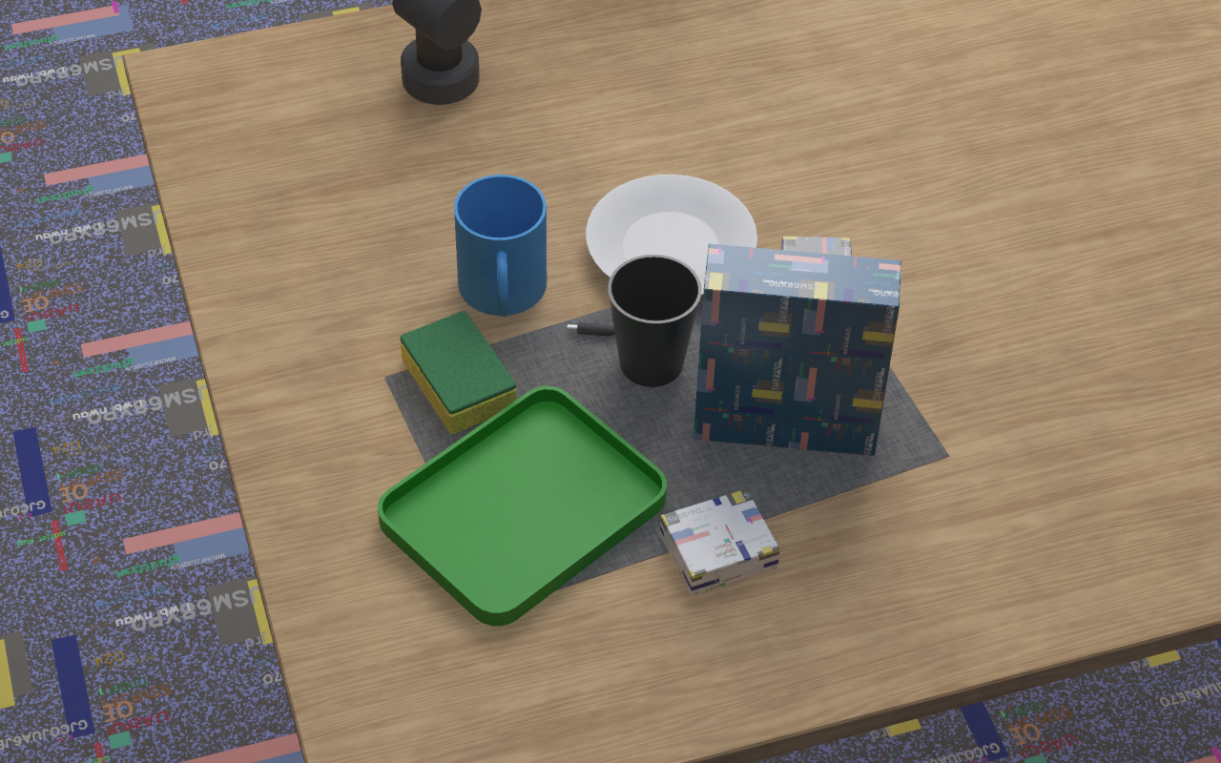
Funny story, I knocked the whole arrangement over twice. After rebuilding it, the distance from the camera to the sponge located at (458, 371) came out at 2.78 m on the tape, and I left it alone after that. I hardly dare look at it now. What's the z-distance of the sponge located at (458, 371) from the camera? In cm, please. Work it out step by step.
Depth ≈ 278.0 cm (your figure)
Answer: 278.0 cm
